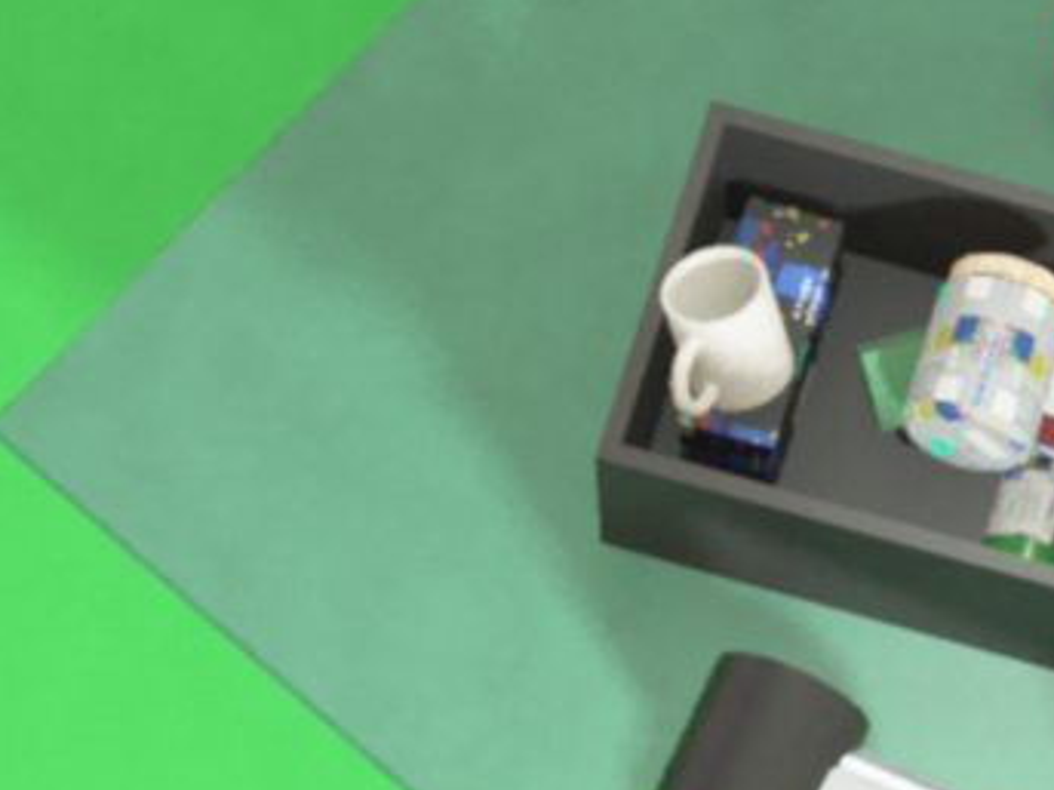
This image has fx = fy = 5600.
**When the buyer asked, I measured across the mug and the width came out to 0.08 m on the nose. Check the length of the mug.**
0.12 m.

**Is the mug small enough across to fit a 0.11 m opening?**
Yes.

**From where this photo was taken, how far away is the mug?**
4.24 m.

